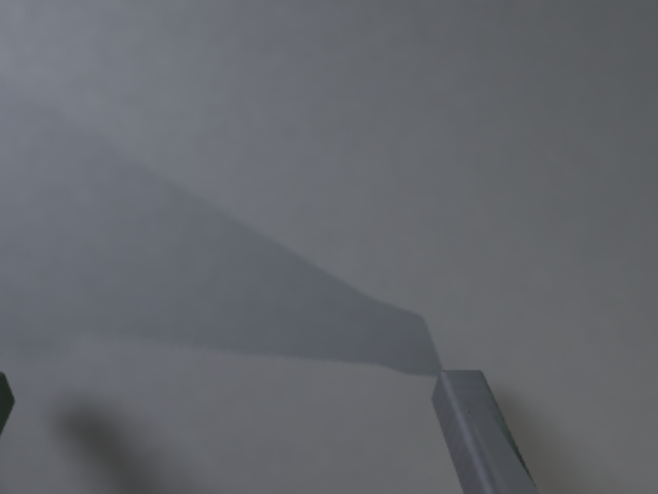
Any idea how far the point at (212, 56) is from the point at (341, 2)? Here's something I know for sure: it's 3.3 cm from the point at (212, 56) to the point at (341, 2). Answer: 3.3 cm
